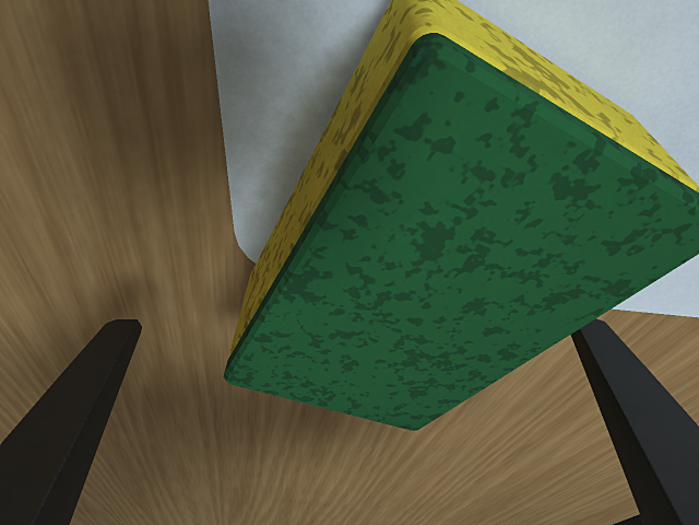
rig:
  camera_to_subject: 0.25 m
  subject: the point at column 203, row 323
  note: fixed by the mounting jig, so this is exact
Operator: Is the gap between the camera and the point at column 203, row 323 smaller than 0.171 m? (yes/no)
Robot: no
